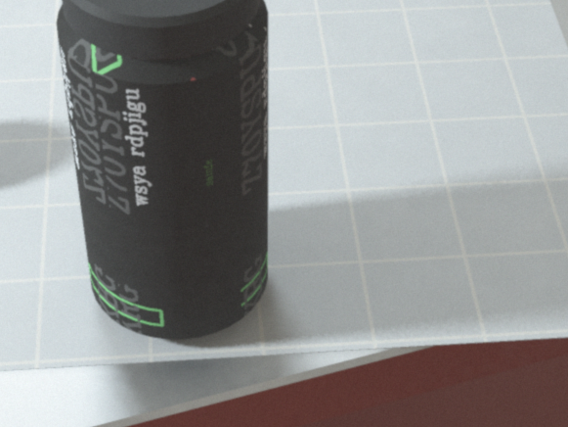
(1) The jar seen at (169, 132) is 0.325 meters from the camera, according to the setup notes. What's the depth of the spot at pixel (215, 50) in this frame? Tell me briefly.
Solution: Relative to the camera, the spot at pixel (215, 50) sits at a depth of 0.318 meters.
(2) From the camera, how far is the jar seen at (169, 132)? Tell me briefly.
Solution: The z-distance from the camera to the jar seen at (169, 132) is 0.325 meters.
